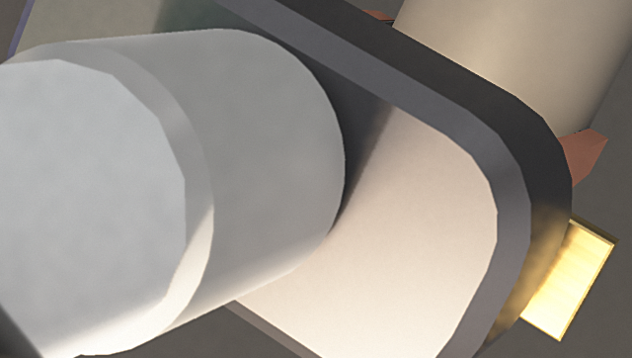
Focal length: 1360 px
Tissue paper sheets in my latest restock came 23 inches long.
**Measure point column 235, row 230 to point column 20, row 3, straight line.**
Roughly 19.6 inches.

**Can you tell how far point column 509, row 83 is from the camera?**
About 13.5 inches.

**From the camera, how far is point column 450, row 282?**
That's 8.9 inches.

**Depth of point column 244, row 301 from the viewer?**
9.6 inches, roughly.

